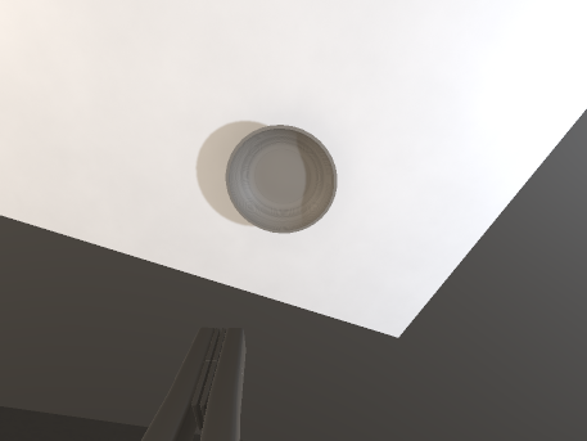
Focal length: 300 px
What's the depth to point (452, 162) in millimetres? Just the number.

304

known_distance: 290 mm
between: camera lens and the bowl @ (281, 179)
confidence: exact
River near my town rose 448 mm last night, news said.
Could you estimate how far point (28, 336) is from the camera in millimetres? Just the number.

403

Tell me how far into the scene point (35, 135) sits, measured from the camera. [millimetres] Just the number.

283

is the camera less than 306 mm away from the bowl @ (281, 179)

Yep.

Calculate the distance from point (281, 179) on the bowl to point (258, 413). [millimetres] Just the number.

402

